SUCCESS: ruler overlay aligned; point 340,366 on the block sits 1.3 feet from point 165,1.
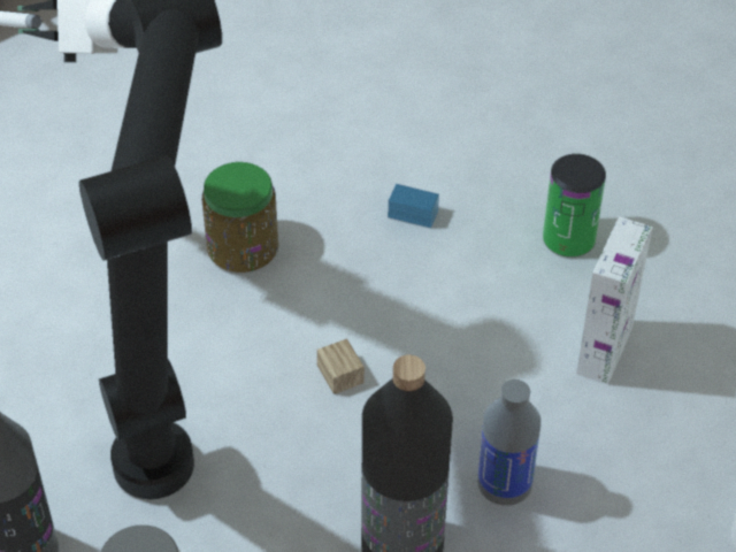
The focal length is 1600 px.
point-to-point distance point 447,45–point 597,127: 0.6 feet
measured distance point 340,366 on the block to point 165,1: 1.3 feet
